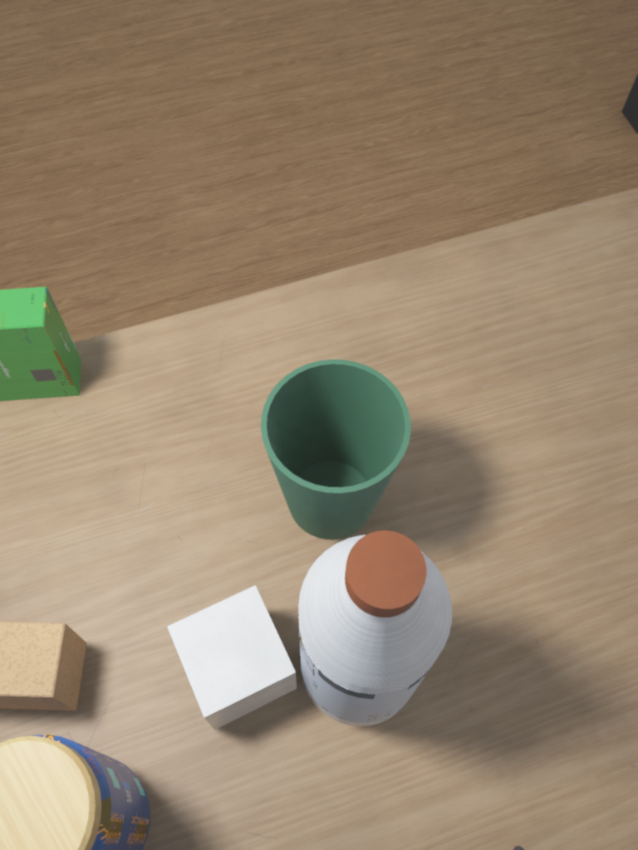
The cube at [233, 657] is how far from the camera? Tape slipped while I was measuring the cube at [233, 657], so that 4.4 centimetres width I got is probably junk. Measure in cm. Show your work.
True size ≈ 5.0 cm
Edges: (189, 678), (278, 637)
Size in pixels = √((278 − 189)² + (678 − 637)²) = 98 px
Focal length ≈ 830 px
Distance from the camera = focal length × true size / size in pixels = 830 × 5.0 / 98 = 42.3 cm
